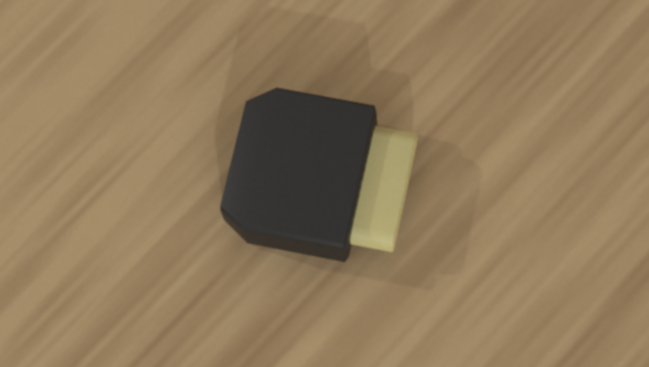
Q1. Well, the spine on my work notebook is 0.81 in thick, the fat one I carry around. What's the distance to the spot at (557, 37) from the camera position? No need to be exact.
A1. About 16 in.

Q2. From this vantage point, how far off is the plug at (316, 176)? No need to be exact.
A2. I'd say 15 in.

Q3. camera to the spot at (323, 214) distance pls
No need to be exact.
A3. It's 15 in away.

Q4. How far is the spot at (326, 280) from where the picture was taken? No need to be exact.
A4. Estimated at 15 in.

